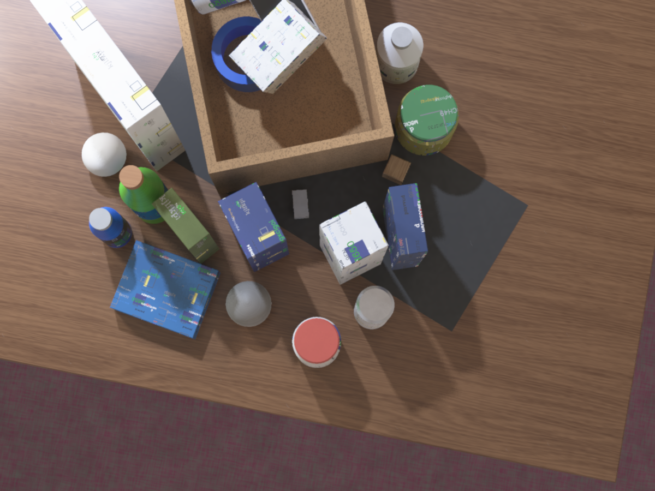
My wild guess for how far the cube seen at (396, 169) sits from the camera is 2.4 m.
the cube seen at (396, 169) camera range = 1.85 m
